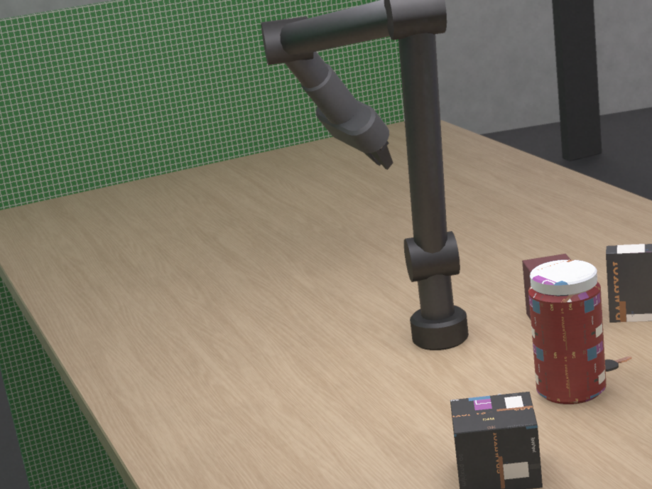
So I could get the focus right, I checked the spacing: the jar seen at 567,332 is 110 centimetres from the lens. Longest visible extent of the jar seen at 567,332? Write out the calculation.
Distance = 110.0 cm (given)
Opposite edges: (562, 260), (573, 404)
Apparent span = √((573 − 562)² + (404 − 260)²) = 144 px
Focal length ≈ 1310 px
True span = distance × apparent span ÷ focal length = 110.0 × 144 ÷ 1310 = 12.1 cm
